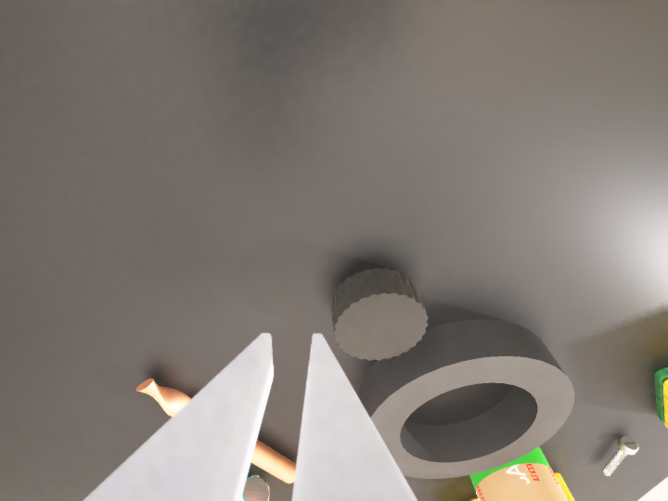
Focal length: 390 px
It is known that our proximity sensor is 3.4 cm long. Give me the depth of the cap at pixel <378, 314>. 16.9 cm
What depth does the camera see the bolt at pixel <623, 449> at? 28.2 cm
